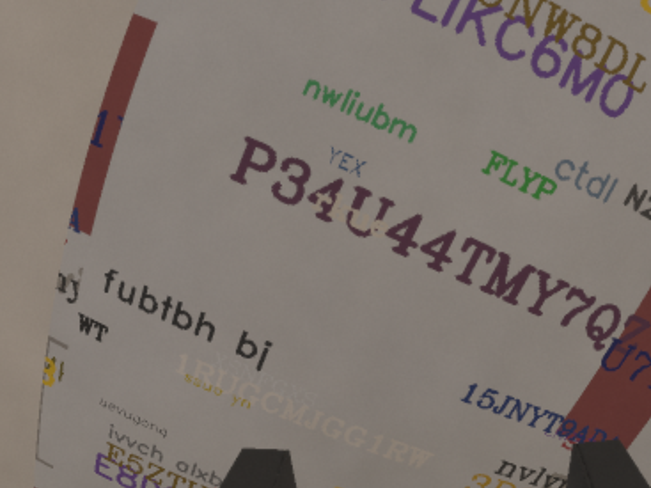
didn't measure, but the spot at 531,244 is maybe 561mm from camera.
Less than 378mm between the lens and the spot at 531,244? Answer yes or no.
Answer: Yes.
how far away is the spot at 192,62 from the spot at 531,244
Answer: Just about 84mm.
